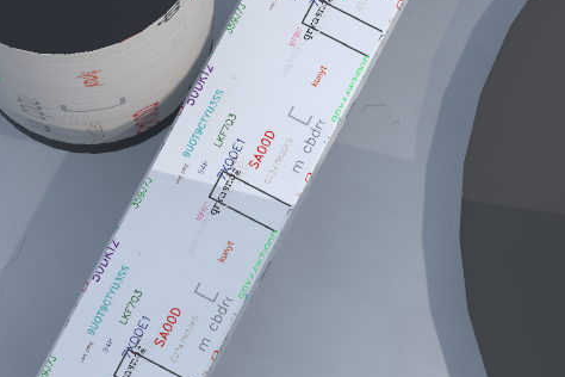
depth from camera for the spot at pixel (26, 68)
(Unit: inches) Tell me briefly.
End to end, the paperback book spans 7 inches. 17 inches from the camera.
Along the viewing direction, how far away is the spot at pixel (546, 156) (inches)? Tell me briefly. Around 21 inches.
